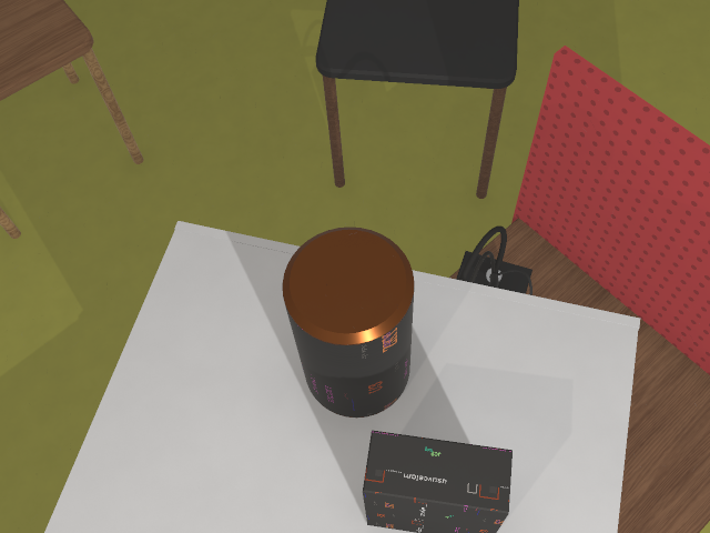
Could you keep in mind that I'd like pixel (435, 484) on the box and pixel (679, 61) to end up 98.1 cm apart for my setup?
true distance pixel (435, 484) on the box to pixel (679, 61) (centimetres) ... 221.4
